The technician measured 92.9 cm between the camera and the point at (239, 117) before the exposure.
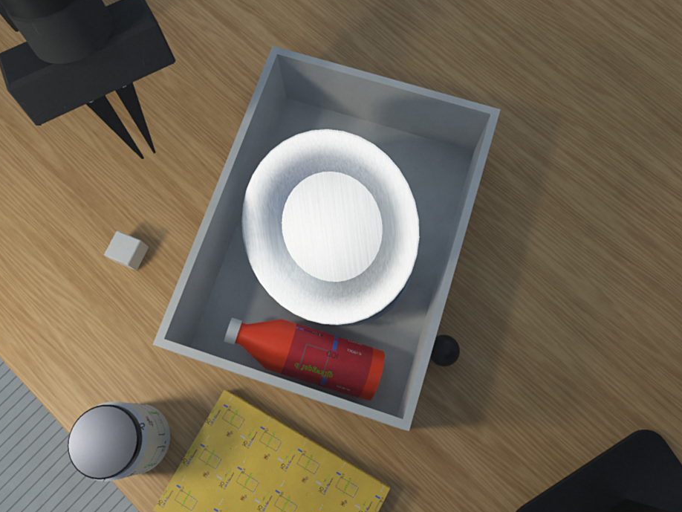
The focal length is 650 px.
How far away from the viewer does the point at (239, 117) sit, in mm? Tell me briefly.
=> I'll go with the given 929 millimeters.
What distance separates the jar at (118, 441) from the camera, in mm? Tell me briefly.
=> 708 millimeters from the camera.
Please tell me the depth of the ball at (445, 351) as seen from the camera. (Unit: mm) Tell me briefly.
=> 804 millimeters from the camera.
